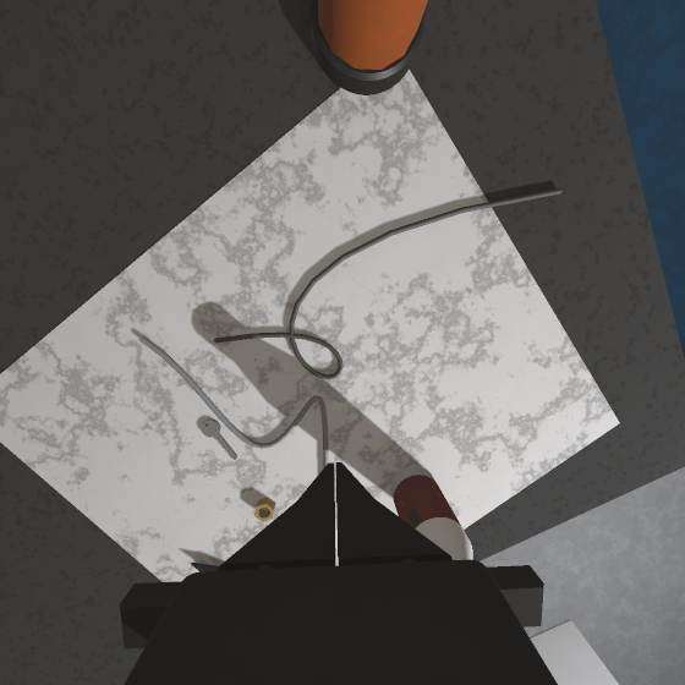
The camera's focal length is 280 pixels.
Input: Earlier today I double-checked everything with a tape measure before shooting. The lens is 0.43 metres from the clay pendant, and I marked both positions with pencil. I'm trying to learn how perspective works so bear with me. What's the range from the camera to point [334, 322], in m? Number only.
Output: 0.274
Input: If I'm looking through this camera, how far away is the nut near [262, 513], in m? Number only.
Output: 0.303
